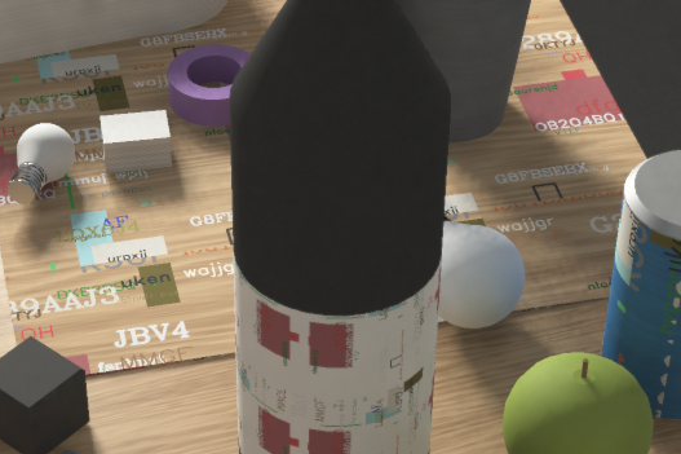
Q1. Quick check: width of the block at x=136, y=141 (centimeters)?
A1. 3.7

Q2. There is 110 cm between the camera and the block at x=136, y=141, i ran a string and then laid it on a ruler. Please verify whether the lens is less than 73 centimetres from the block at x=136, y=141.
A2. No

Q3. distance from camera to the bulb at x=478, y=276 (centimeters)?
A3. 98.3

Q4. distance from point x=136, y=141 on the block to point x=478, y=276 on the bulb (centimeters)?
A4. 22

